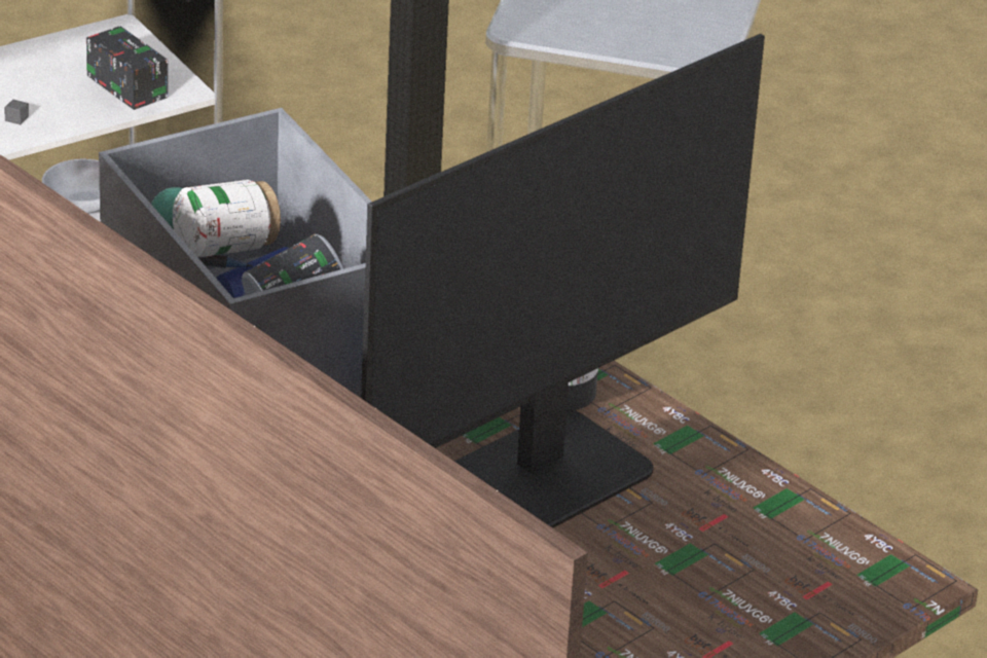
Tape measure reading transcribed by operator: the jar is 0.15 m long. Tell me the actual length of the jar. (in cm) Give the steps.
Real span ~ 15.0 cm, as given
There's nothing to calculate: the length is 15.0 cm.
